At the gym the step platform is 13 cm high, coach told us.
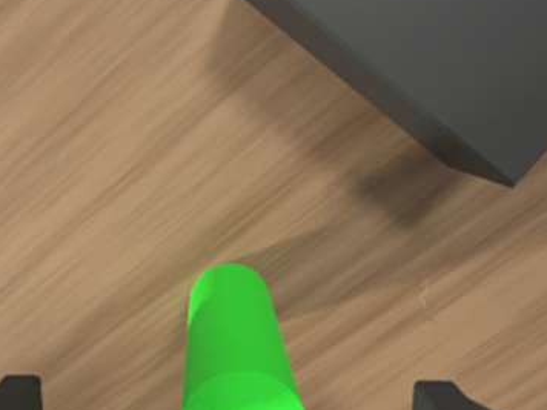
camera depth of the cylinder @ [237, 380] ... 7.9 cm
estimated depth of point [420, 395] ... 9.1 cm
